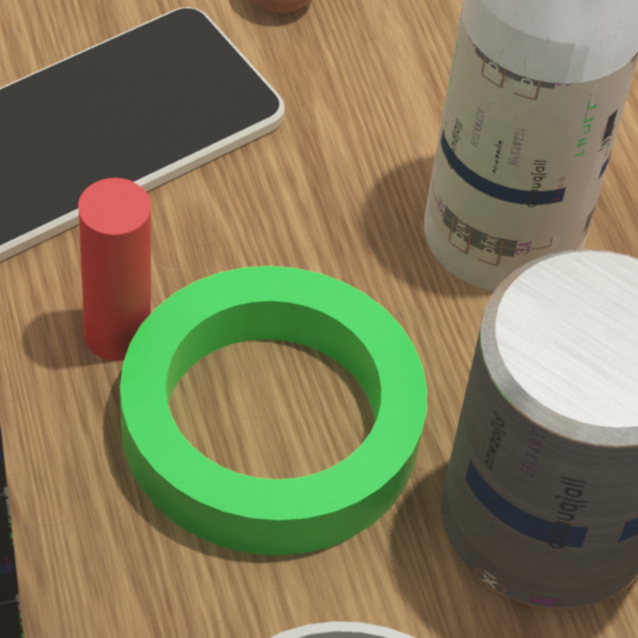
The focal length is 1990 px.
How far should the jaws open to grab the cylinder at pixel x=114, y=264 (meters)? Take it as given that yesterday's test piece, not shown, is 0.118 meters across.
That'd be about 0.024 meters.

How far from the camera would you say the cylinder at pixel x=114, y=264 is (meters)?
Somewhere near 0.689 meters.

